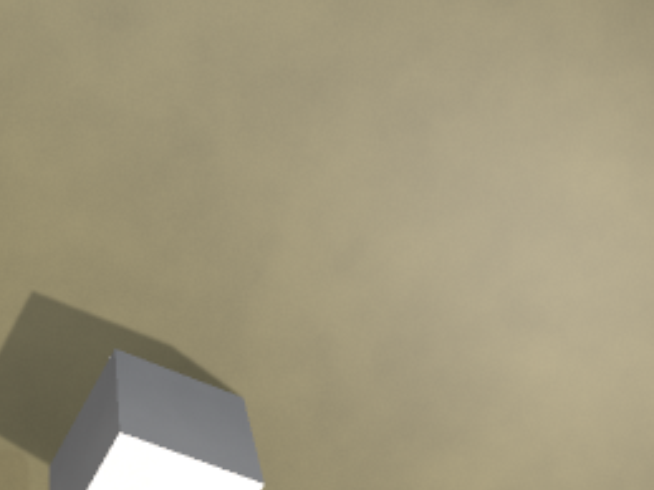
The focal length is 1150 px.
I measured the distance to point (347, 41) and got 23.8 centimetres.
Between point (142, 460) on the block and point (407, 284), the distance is 7.2 centimetres.
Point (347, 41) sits 23.8 centimetres from the camera.
